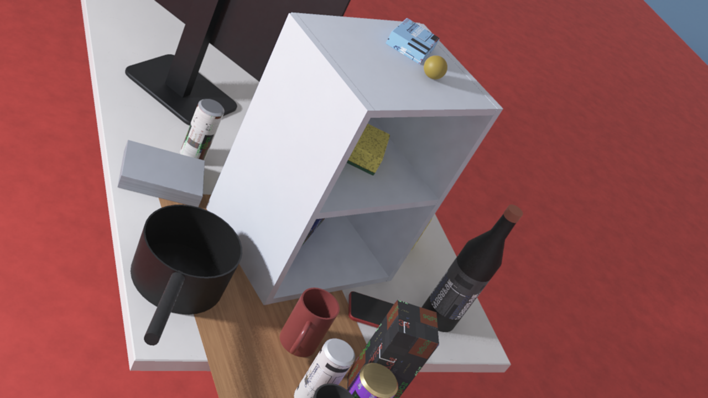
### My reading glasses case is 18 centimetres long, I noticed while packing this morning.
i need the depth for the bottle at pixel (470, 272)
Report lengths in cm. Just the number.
153

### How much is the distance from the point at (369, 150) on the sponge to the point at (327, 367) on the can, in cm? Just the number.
41

